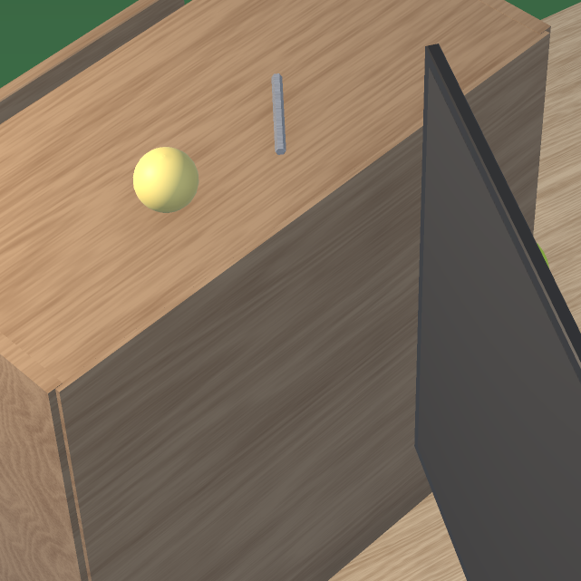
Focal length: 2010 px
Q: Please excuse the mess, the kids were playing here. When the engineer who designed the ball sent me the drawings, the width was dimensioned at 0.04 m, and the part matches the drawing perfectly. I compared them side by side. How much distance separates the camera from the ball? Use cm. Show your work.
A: Physical span = 4.0 cm, as given
Endpoints: (133, 179), (198, 179)
Apparent span = 198 - 133 = 65 px
Depth = focal length * physical span / apparent span = 2010 * 4.0 / 65 = 123.7 cm
